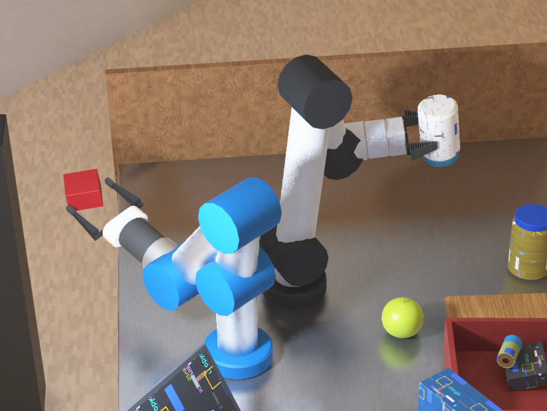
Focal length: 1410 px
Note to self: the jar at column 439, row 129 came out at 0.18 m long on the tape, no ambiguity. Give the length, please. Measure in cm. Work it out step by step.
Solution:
True size ≈ 18.0 cm (your figure)
There's nothing to calculate: the length is 18.0 cm.
